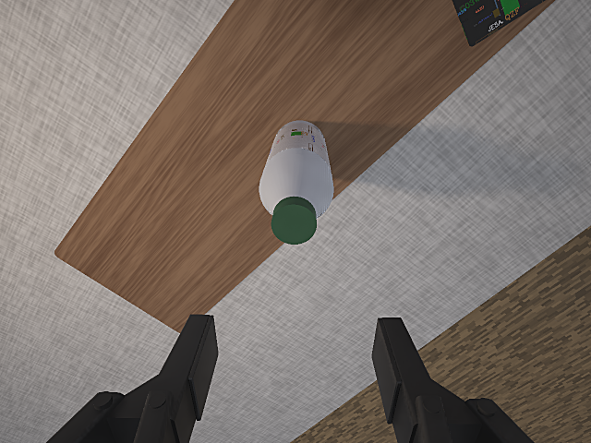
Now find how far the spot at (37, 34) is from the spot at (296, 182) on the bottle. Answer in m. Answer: 0.329 m
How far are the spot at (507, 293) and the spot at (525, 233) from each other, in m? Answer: 1.454 m
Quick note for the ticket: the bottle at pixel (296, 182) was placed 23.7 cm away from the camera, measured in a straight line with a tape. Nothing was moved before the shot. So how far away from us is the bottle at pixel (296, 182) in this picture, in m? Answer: 0.237 m
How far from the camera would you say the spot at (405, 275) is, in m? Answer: 0.469 m
